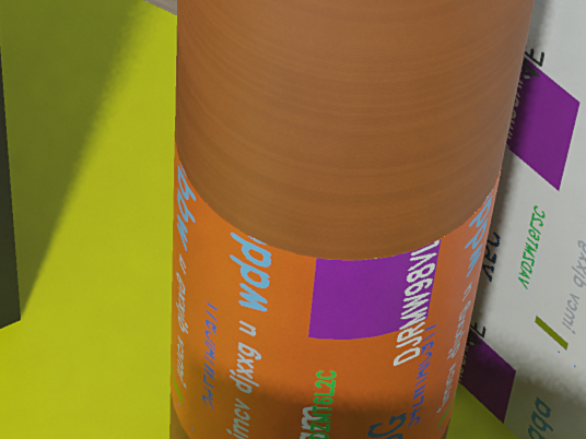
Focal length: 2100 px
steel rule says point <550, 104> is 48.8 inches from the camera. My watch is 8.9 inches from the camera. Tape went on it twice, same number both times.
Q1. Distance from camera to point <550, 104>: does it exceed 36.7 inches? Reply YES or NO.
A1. YES

